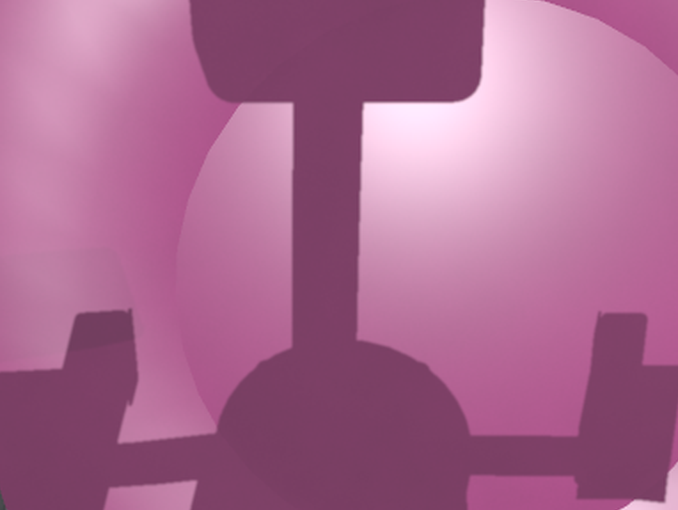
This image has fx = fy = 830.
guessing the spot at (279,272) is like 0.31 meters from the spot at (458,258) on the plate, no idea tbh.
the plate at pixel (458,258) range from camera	0.195 meters
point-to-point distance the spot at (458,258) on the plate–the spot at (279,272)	0.042 meters
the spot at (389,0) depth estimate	0.183 meters
